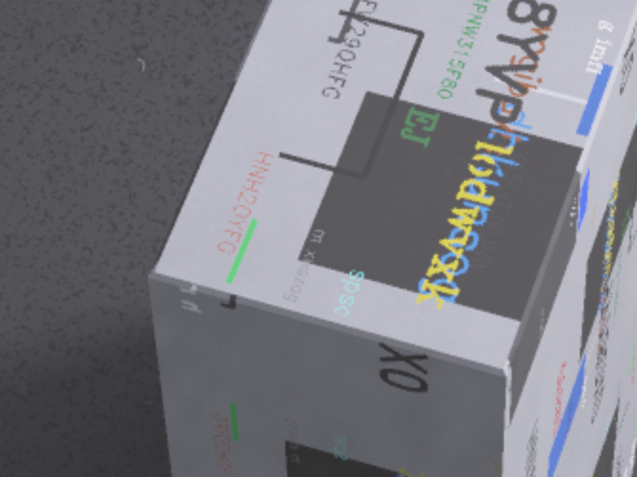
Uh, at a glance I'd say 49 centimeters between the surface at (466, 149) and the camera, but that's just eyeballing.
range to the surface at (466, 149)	54 centimeters
